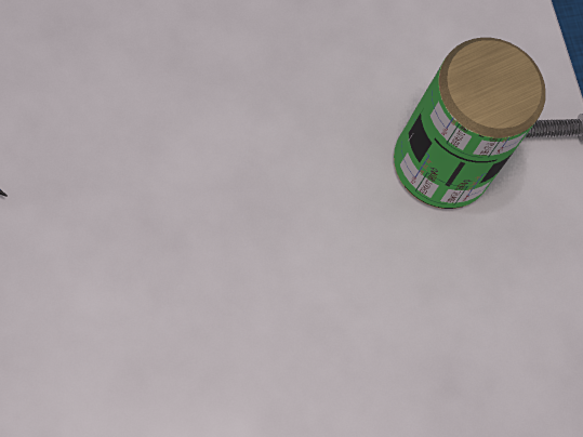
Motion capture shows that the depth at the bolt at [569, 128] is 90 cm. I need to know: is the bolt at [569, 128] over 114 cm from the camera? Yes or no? no
